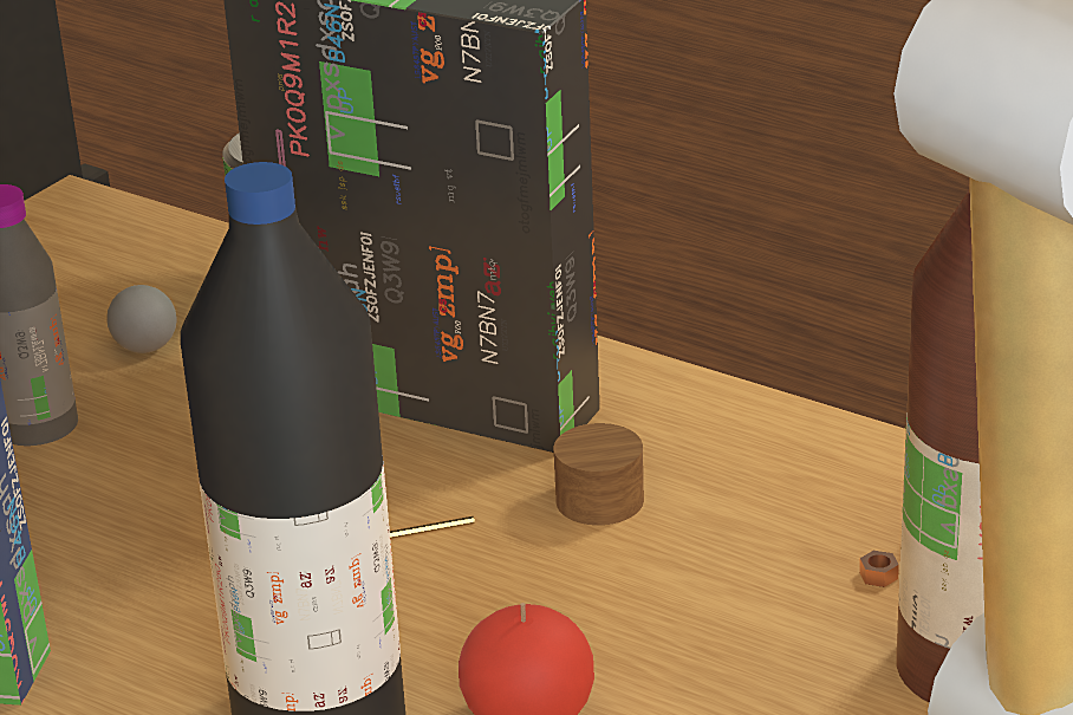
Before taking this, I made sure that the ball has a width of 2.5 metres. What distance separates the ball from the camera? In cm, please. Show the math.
2.5 metres can't be right, so I'll go by the picture.
True span ≈ 4.2 cm
Endpoints: (117, 343), (165, 295)
Span in pixels = sqrt((165 - 117)^2 + (343 - 295)^2) = 68 px
Focal length ≈ 2610 px
Depth = focal length * true span / span in pixels = 2610 * 4.2 / 68 = 161.2 cm
